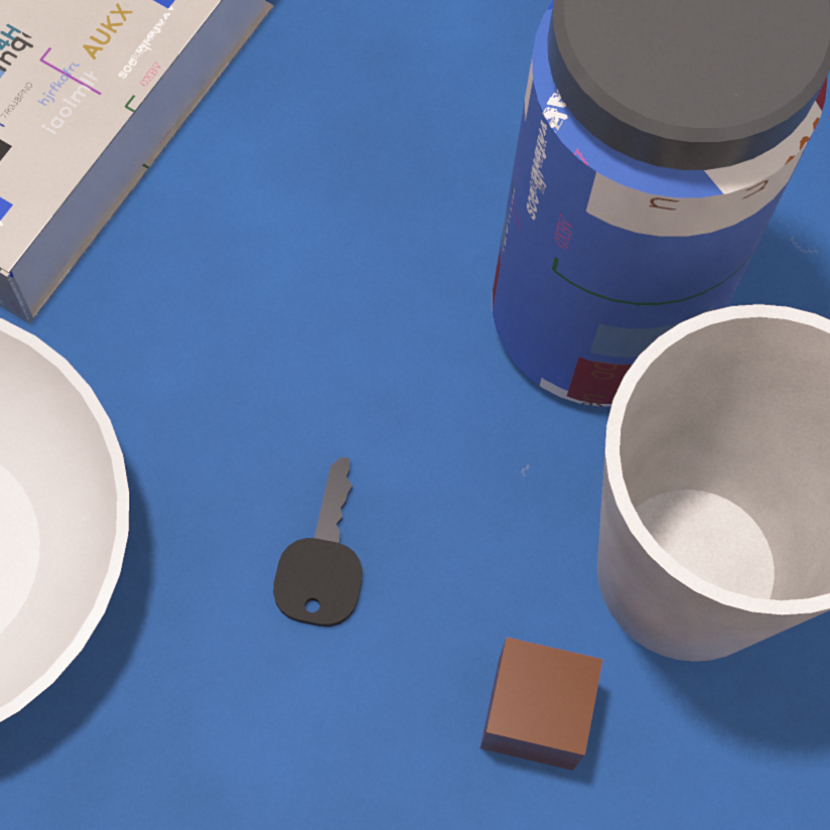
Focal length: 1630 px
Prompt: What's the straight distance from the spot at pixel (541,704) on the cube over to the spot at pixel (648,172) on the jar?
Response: It comes to 0.138 metres.

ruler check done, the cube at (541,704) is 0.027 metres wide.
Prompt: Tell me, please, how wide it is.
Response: 0.027 metres wide.

